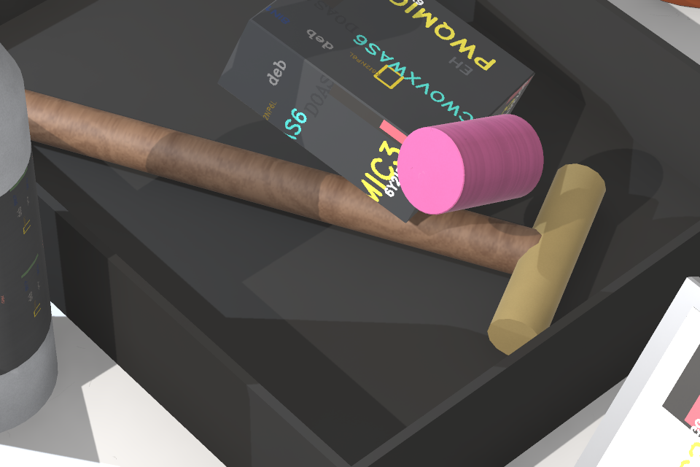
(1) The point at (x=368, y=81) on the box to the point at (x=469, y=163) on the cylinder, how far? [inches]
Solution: Roughly 3.6 inches.
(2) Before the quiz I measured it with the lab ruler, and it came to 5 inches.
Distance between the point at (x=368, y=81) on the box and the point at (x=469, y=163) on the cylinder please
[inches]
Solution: Using the given value, 5 inches.
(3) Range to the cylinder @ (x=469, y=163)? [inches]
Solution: It's 59.8 inches away.
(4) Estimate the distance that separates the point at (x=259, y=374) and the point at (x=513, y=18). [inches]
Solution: It comes to 14.4 inches.
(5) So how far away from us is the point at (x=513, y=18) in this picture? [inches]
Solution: Depth: 69.9 inches.
